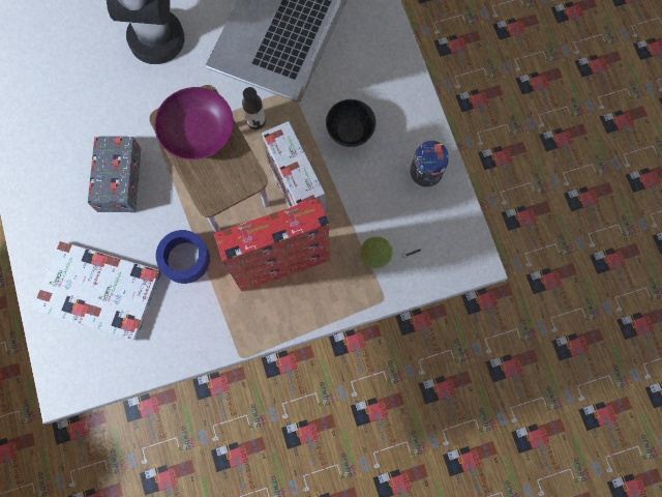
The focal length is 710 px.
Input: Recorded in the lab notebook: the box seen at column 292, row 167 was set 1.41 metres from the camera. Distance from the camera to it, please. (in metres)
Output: 1.41 metres
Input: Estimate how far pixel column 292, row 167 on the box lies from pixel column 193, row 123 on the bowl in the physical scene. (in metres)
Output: Around 0.23 metres
